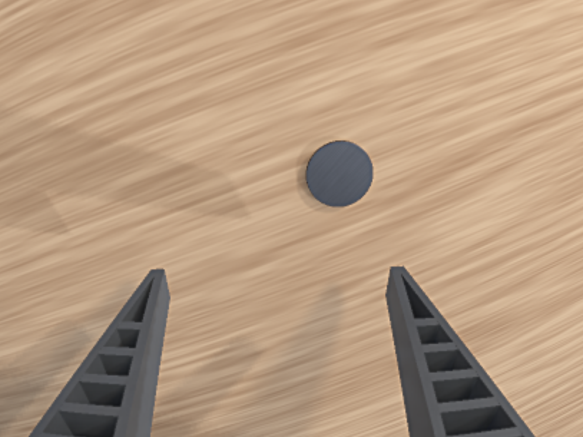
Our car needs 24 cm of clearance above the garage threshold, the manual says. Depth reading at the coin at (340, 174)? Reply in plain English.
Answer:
Approximately 17.6 cm.
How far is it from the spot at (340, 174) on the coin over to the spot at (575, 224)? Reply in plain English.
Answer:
Close to 10.3 cm.
